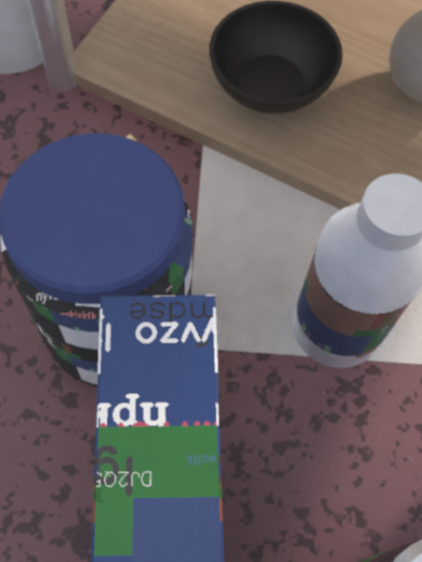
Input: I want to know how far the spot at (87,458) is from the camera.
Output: 376 mm
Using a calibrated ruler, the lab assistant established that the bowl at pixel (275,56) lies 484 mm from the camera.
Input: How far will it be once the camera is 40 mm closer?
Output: 444 mm
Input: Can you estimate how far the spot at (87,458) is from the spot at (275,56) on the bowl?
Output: 289 mm
